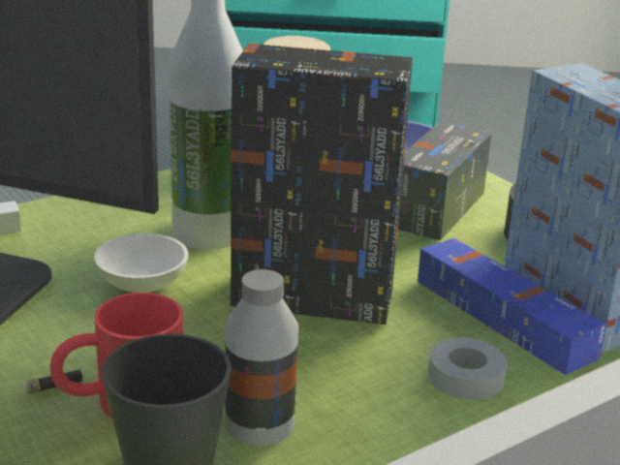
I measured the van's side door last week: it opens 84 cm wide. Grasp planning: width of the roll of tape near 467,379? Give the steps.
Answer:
Depth ≈ 86.1 cm
Opposite edges: (429, 363), (504, 374)
Apparent span = √((504 - 429)² + (374 - 363)²) = 76 px
Focal length ≈ 1050 px
True span = depth × apparent span / focal length = 86.1 × 76 / 1050 = 6.2 cm
